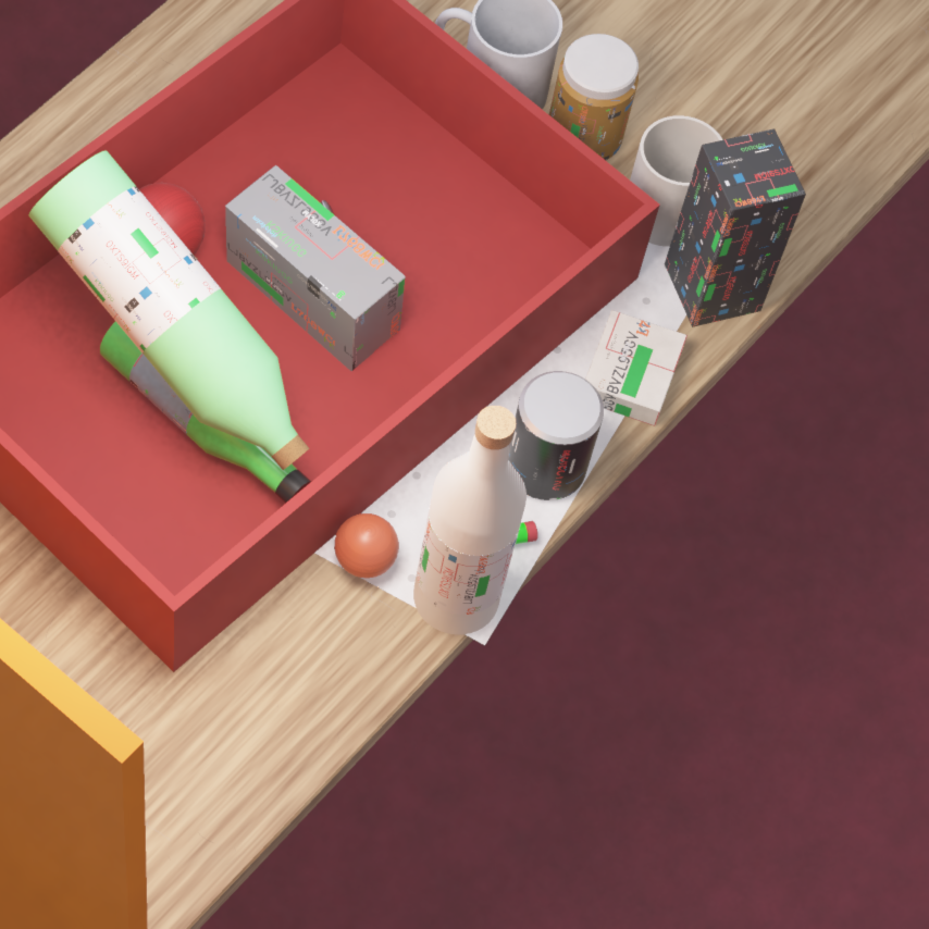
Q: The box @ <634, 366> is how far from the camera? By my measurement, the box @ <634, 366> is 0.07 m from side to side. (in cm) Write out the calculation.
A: Physical size = 7.0 cm, as given
Edge pixels: (595, 353), (670, 380)
Size in the image = sqrt((670 - 595)**2 + (380 - 353)**2) = 80 px
Focal length ~ 2450 px
Distance from the camera = focal length * physical size / size in the image = 2450 * 7.0 / 80 = 214.4 cm
